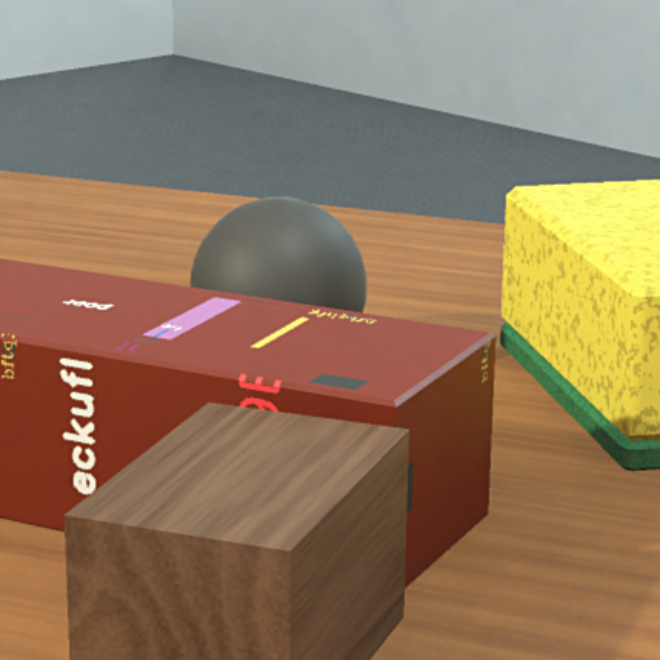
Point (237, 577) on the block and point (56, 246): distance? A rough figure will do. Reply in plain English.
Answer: Approximately 29 centimeters.
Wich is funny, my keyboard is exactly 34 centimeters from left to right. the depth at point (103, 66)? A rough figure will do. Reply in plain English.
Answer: That's 428 centimeters.
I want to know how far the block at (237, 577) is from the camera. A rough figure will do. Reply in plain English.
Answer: The depth is 30 centimeters.
